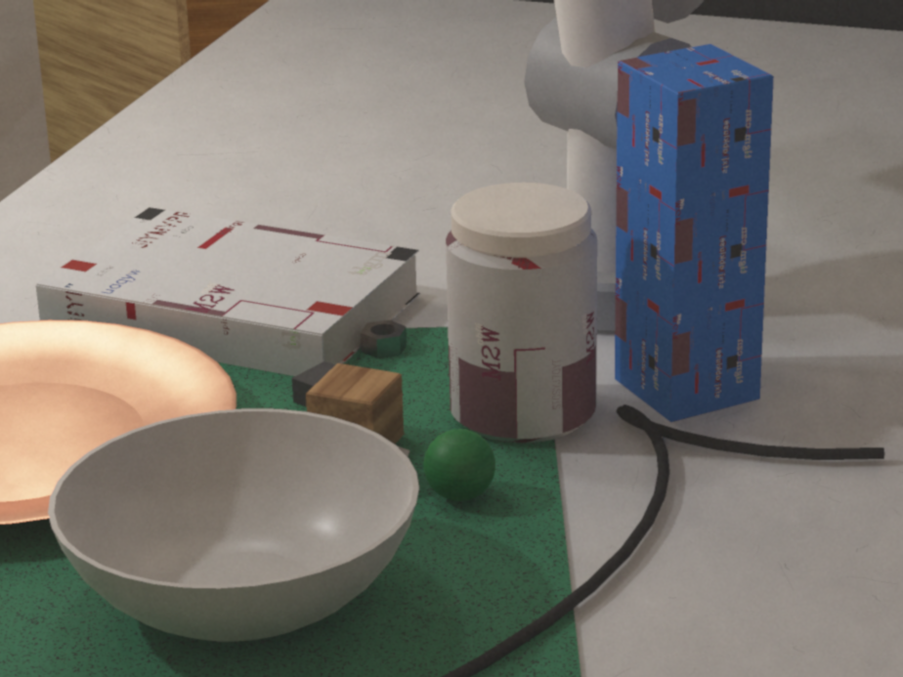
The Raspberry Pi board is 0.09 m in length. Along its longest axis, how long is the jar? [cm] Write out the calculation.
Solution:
Depth ≈ 133.9 cm
Edge pixels: (521, 183), (521, 443)
Span in pixels = 443 - 183 = 260 px
Focal length ≈ 2320 px
Real span = depth × span in pixels / focal length = 133.9 × 260 / 2320 = 15.0 cm
